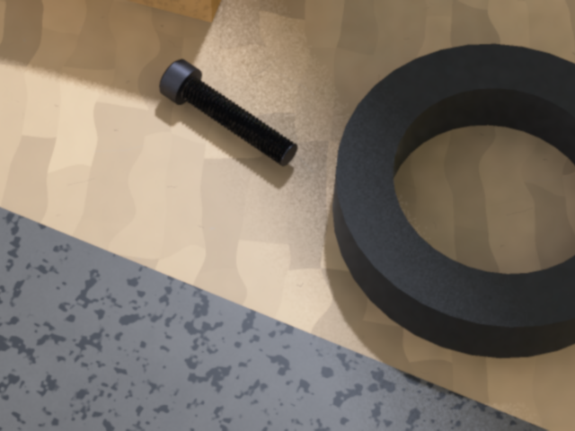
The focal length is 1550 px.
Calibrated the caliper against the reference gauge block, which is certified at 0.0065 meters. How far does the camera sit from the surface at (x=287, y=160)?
0.561 meters.

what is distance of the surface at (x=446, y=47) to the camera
0.597 meters.

